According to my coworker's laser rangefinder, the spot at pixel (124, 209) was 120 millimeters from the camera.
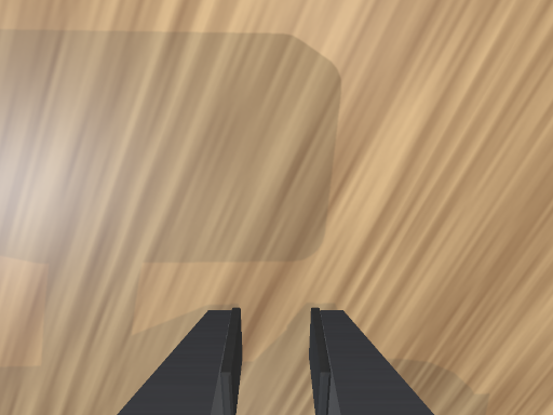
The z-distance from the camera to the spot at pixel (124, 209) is 120 millimeters.
